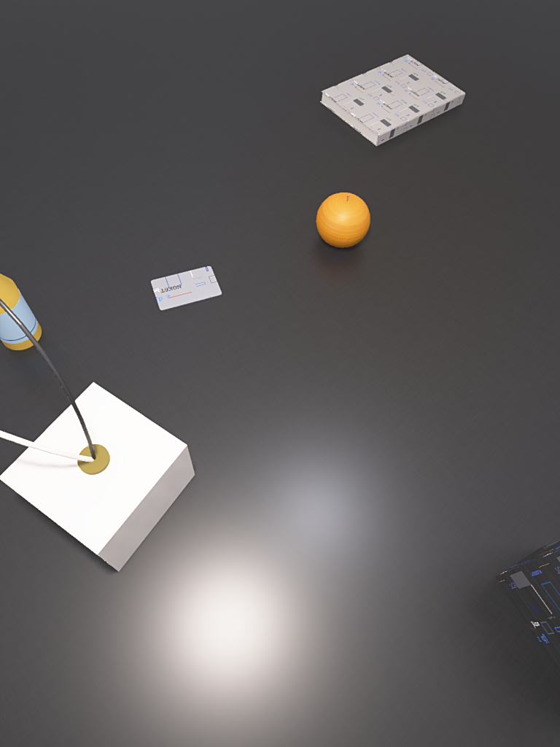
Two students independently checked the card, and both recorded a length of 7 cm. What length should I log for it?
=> It's 7 cm.
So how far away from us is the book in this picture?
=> 75.7 cm.
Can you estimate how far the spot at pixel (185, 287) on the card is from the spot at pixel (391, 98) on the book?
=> Straight line: 44.2 cm.
